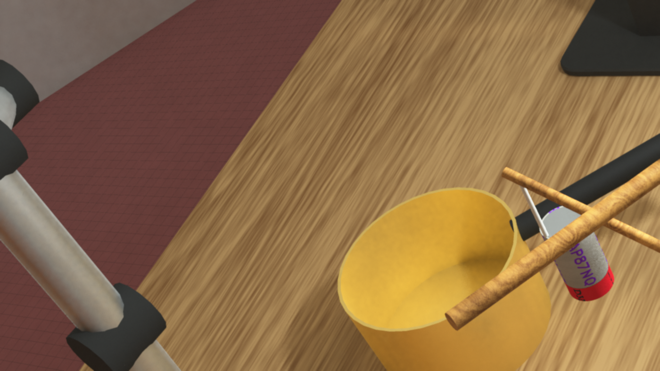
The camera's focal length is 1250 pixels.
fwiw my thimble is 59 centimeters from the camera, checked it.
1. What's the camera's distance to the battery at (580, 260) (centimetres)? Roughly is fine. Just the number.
66
